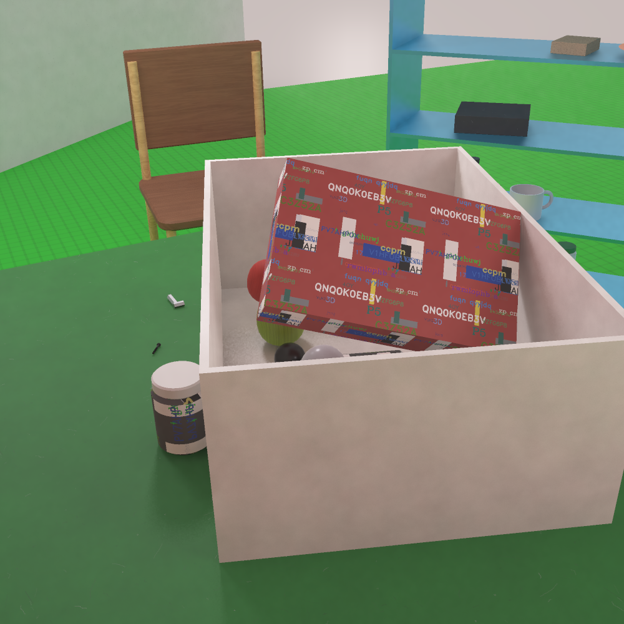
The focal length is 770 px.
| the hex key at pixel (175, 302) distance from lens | 47.8 inches |
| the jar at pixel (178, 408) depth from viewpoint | 33.7 inches |
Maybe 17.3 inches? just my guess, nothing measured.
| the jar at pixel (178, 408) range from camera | 33.7 inches |
